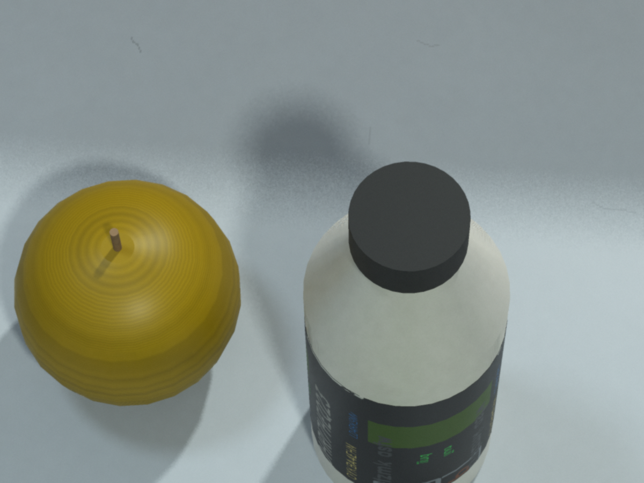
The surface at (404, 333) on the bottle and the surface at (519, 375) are 5 inches apart.
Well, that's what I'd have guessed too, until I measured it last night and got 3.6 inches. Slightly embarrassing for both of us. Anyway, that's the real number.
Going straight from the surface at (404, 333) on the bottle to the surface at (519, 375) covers 3.6 inches.
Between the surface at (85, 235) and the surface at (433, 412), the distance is 3.3 inches.
